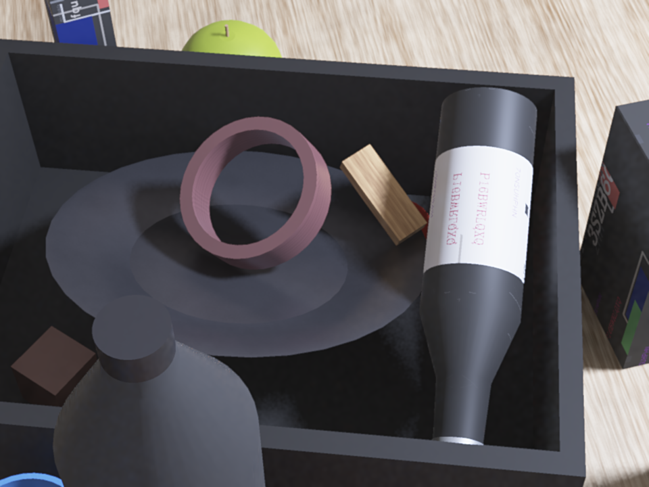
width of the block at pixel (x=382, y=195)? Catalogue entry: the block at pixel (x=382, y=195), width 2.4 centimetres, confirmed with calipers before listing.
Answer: 2.4 centimetres
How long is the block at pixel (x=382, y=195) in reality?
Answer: 6.5 centimetres
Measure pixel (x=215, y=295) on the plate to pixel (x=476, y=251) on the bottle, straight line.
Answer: 16 centimetres
